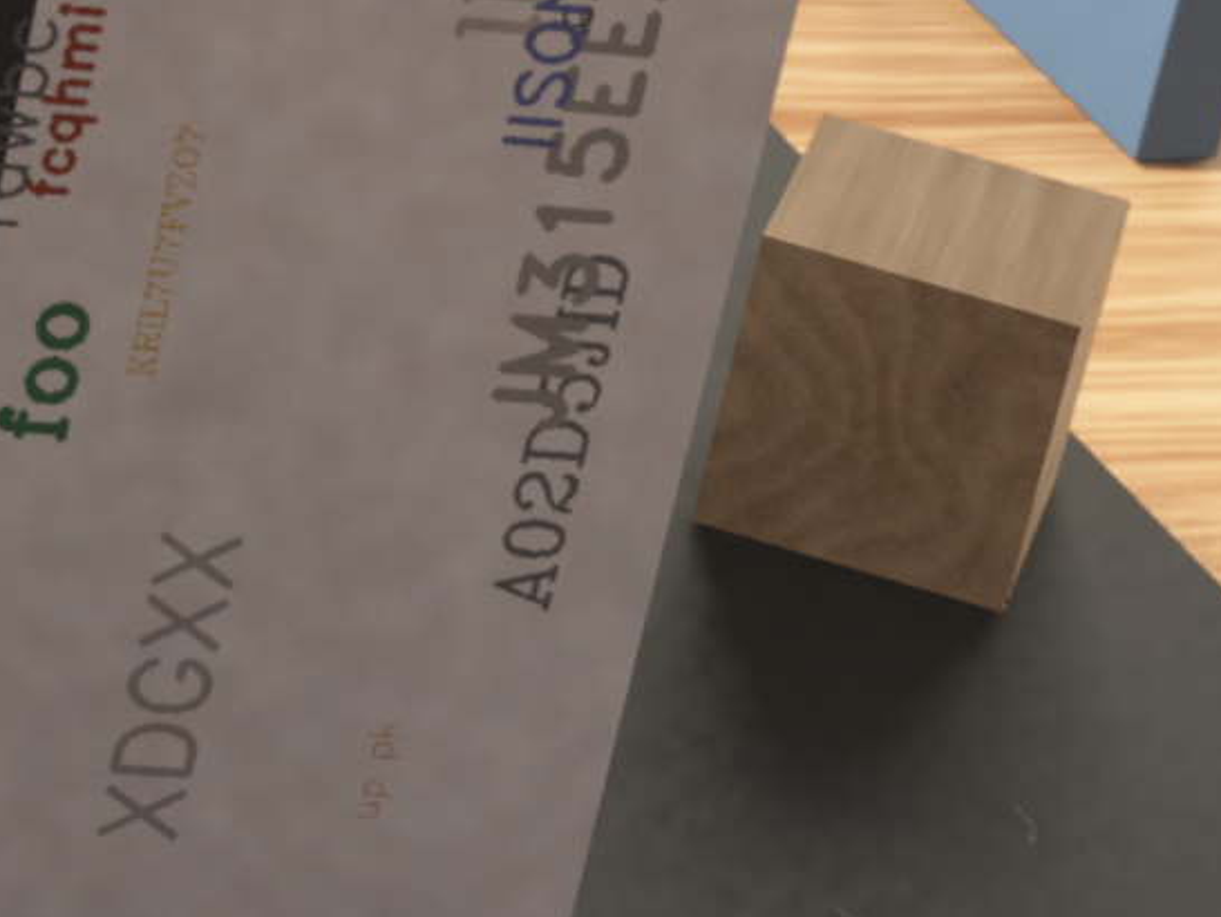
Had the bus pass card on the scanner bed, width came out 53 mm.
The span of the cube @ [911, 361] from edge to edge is 40 mm.
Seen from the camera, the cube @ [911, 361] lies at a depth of 937 mm.
